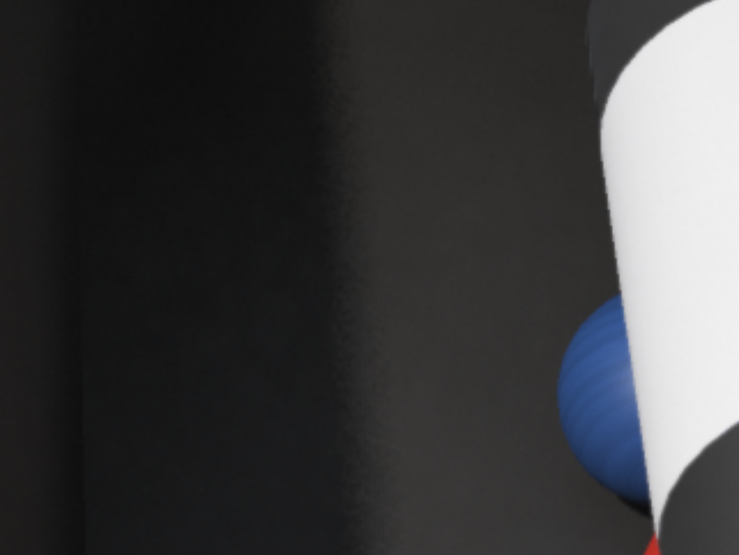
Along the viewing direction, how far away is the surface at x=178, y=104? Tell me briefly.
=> Close to 684mm.
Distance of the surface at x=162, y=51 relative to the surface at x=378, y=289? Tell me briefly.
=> approx 74mm
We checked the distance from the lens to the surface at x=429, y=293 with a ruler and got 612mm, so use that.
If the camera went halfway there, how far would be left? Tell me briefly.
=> That comes to 306mm.
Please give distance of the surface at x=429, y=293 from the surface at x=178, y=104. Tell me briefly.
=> I get 64mm.
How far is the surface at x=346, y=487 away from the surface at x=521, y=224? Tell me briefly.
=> I get 63mm.
